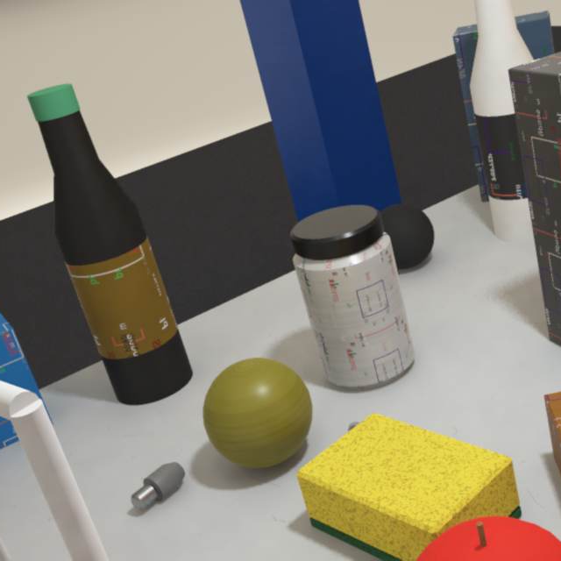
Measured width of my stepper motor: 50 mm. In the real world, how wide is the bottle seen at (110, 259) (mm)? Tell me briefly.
Roughly 58 mm.
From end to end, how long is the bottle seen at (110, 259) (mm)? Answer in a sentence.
I make the bottle seen at (110, 259) about 234 mm.
